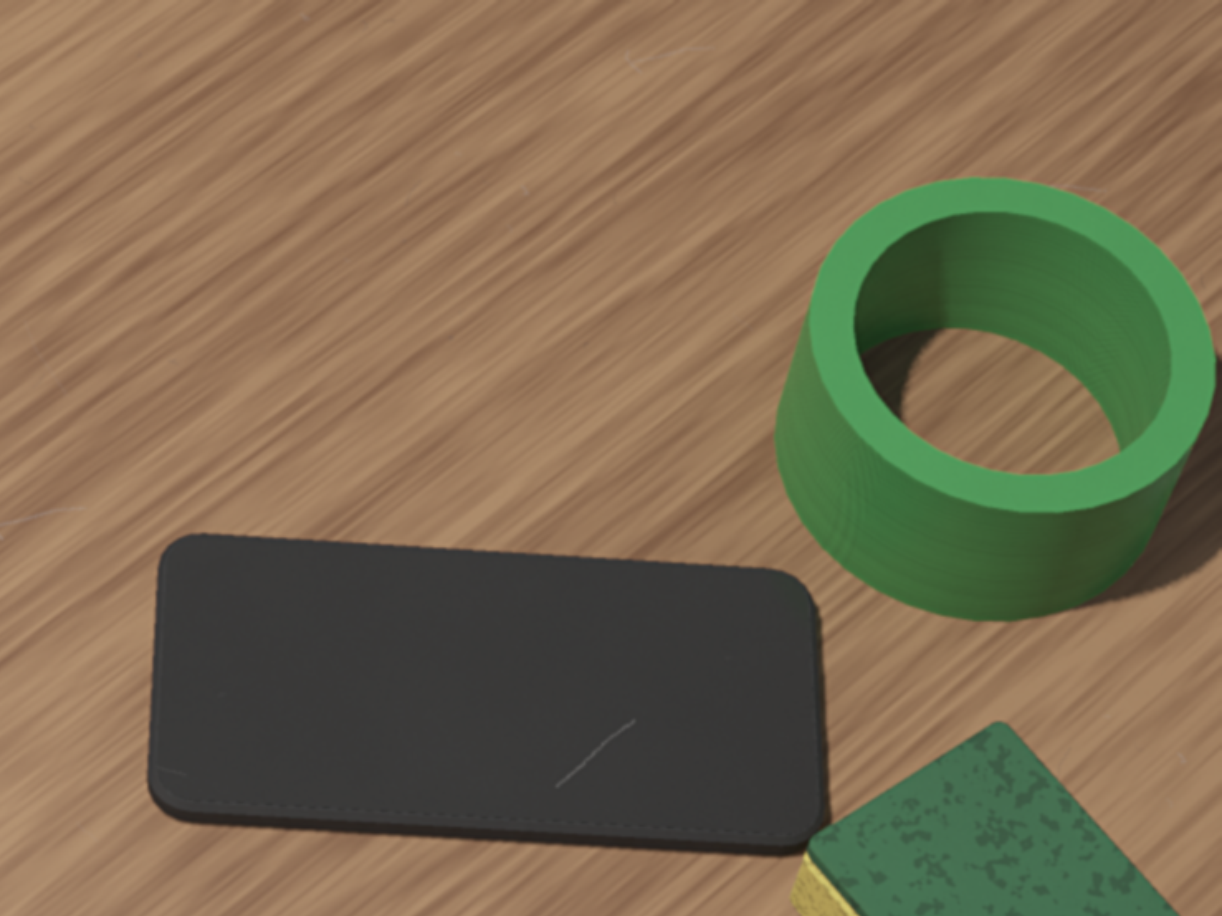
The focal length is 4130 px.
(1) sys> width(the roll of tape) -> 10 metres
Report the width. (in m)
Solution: Roughly 0.093 metres. The 10 metres figure must have the wrong number or unit.
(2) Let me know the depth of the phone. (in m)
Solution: 0.952 metres
